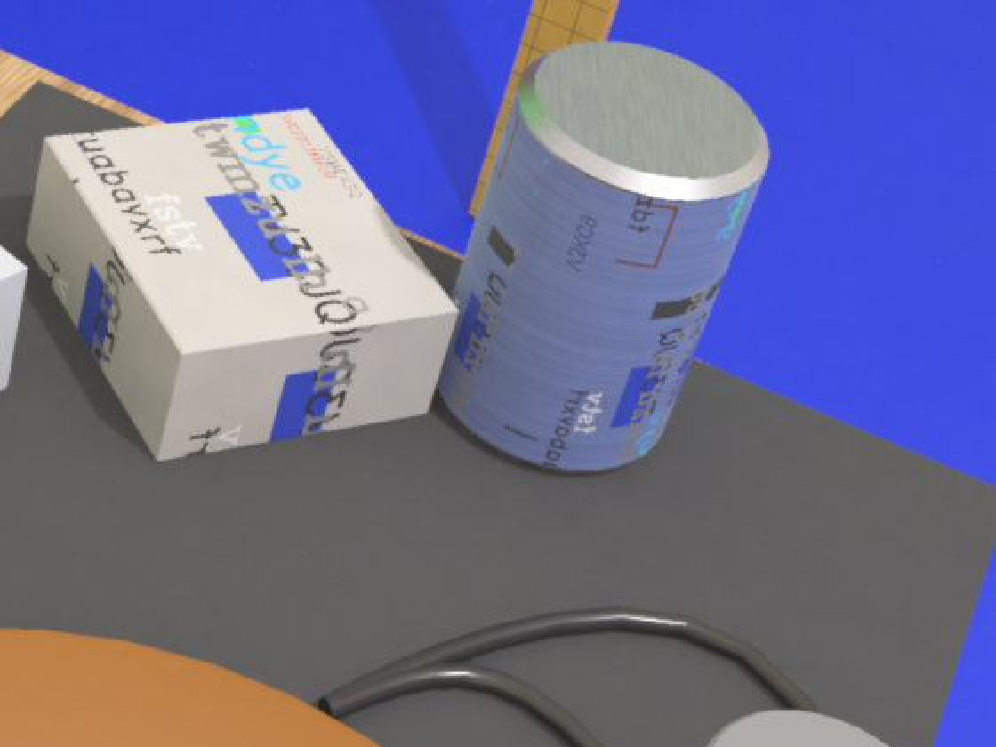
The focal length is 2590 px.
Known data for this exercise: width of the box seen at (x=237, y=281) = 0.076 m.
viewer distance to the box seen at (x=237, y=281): 0.541 m
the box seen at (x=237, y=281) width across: 0.076 m
